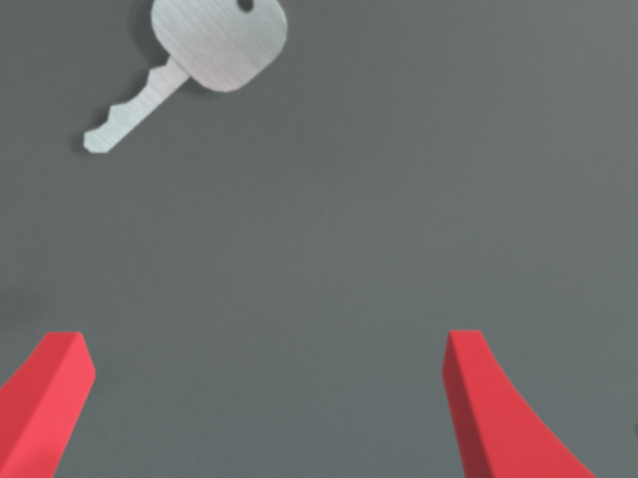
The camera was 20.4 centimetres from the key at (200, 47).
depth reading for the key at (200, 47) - 20.4 centimetres
